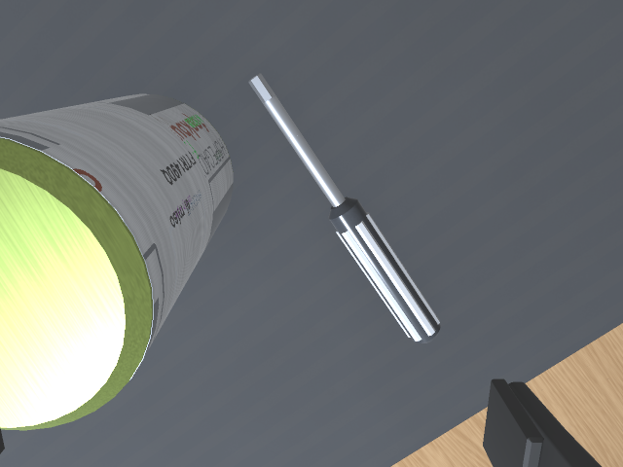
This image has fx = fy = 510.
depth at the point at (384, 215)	22 cm
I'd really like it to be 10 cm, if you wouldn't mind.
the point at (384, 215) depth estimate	22 cm
